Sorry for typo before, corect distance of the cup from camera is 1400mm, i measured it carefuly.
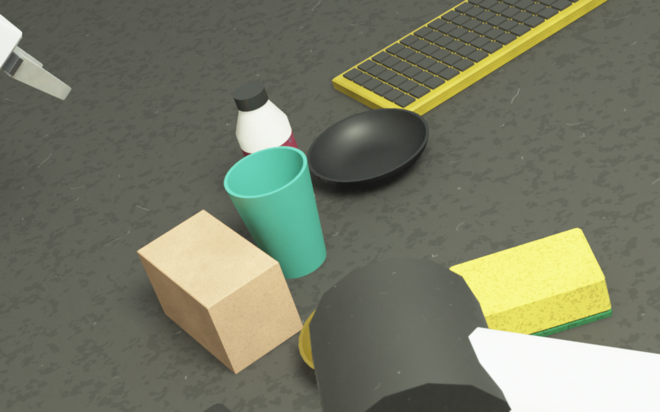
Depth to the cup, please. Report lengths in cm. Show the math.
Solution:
Distance = 140.0 cm (from the question)
No estimate is needed, so the answer is 140.0 cm.
